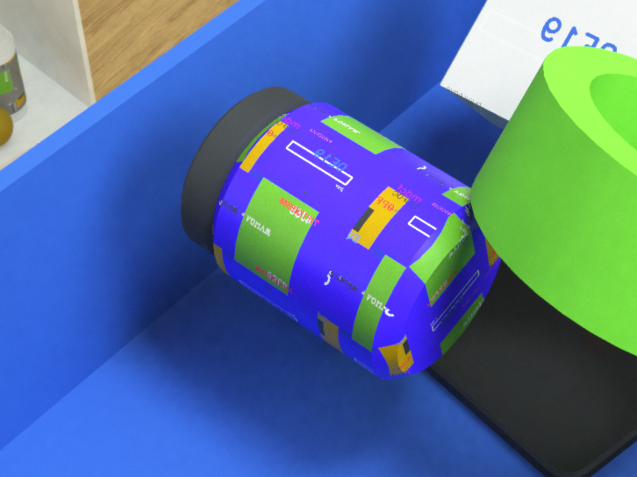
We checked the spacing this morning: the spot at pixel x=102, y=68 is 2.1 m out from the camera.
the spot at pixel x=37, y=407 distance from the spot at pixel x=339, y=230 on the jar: 0.17 m
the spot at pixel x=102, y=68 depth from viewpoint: 2.1 m
